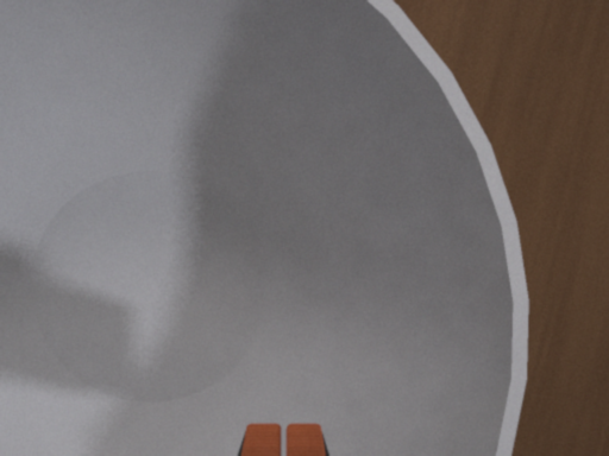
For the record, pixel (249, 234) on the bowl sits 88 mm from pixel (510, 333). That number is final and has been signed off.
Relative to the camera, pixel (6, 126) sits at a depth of 142 mm.
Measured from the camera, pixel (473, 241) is 108 mm away.
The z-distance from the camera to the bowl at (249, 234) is 160 mm.
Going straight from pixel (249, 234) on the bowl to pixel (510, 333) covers 88 mm.
